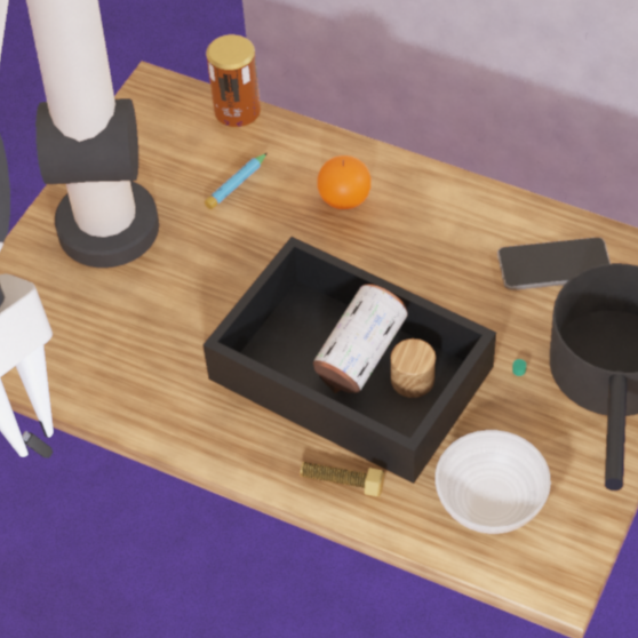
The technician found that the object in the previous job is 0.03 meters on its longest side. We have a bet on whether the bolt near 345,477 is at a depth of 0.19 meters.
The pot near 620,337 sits 2.05 meters from the camera.
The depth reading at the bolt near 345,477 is 1.92 meters.
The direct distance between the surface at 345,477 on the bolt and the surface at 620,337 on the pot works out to 0.41 meters.
